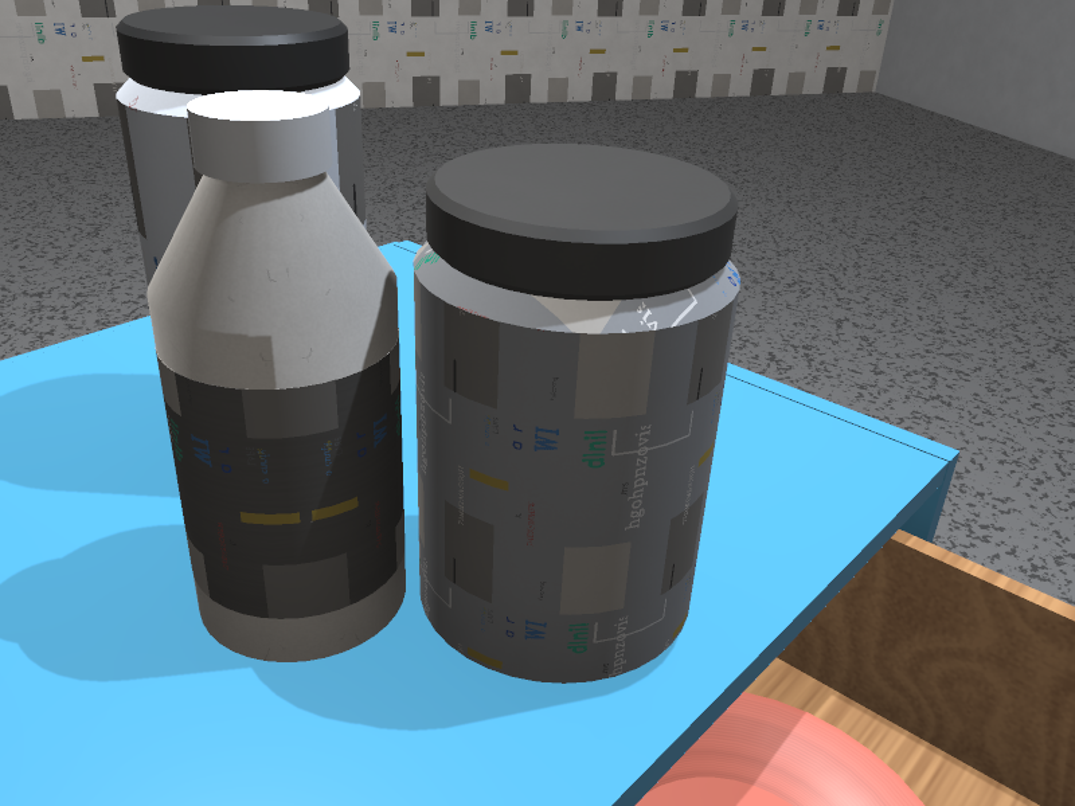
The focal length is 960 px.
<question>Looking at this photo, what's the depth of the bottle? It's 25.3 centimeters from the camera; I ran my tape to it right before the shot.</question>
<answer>It's 25.3 centimeters away.</answer>
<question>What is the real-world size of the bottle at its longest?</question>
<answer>16.8 centimeters end to end.</answer>
